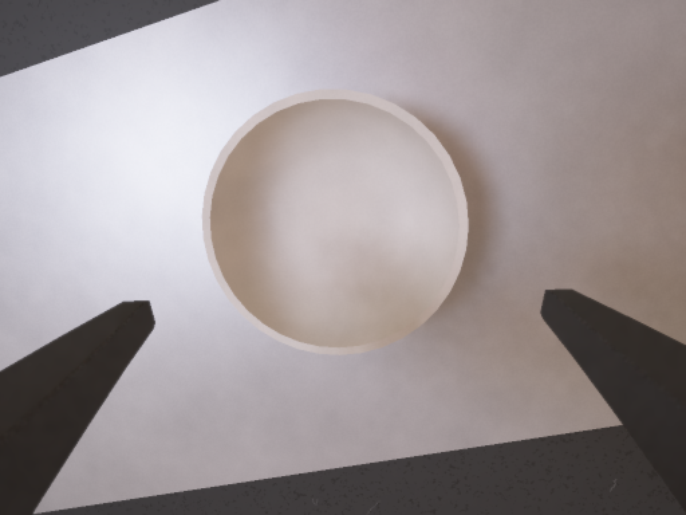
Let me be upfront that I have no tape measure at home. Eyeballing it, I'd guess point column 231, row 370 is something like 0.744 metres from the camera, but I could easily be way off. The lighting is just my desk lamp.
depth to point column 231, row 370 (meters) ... 0.186
